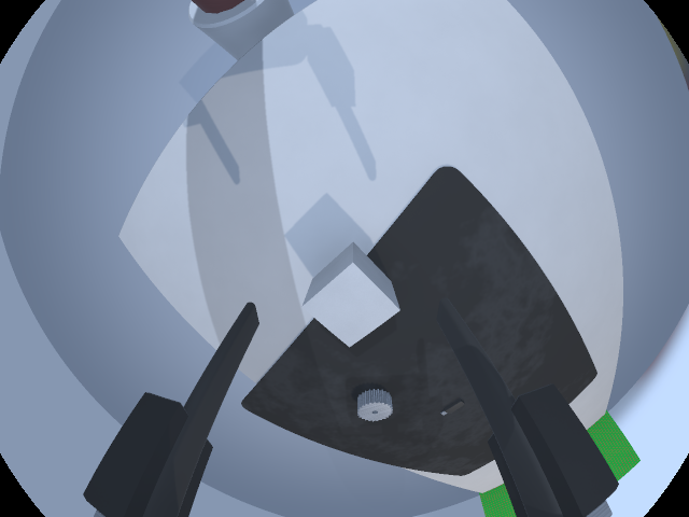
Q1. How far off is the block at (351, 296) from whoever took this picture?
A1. 16.3cm

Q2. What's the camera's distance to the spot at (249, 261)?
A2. 21.2cm

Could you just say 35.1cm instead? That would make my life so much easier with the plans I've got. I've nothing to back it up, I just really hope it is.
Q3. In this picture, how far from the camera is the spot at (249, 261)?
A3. 21.2cm

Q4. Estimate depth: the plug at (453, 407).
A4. 26.4cm

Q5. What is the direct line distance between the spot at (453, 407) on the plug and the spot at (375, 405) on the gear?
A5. 11.9cm

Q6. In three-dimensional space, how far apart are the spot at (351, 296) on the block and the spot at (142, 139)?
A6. 130.9cm

